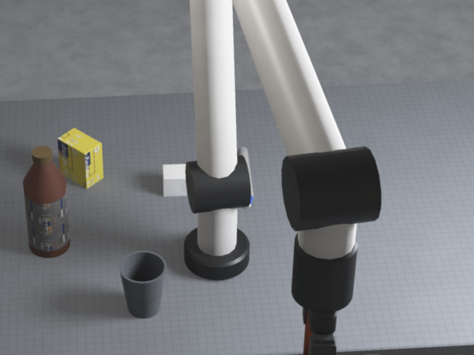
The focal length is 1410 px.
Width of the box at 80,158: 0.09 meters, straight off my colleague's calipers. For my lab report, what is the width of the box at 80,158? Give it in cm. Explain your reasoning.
True size ≈ 9.0 cm (from the question)
So the width is 9.0 cm.
